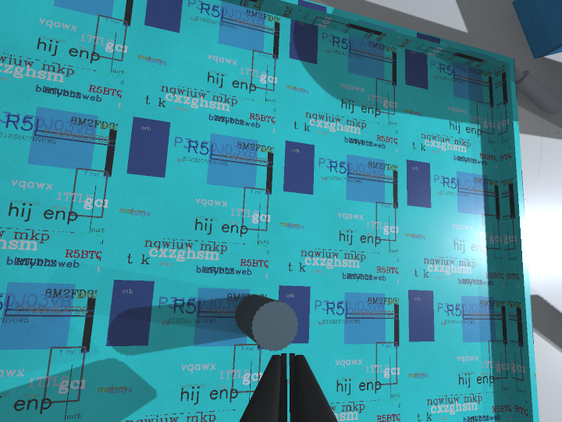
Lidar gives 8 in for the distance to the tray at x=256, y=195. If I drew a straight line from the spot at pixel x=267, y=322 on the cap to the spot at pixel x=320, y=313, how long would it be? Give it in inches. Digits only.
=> 2
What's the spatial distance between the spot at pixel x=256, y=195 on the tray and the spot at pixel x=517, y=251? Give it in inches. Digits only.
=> 7
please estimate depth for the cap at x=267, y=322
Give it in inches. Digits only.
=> 6
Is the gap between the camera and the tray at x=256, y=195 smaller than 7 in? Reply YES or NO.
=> NO.
